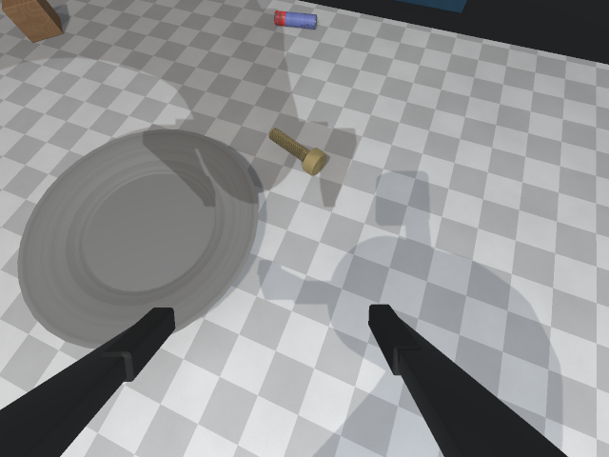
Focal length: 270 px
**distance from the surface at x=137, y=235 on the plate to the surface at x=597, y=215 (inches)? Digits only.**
15.1

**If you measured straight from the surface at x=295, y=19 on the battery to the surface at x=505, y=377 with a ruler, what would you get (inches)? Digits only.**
15.8

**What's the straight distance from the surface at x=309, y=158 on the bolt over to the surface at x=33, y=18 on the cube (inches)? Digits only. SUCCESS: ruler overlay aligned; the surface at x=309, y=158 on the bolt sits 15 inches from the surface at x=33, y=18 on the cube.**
15

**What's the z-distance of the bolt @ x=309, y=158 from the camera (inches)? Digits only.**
9

